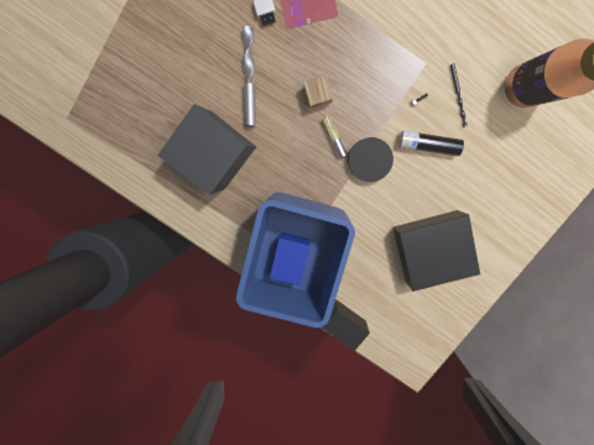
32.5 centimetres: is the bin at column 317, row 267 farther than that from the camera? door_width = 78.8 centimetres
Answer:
yes
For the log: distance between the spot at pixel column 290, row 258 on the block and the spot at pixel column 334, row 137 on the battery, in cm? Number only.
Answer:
13.5
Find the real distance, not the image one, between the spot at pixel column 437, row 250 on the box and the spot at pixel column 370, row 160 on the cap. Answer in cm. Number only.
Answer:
11.8
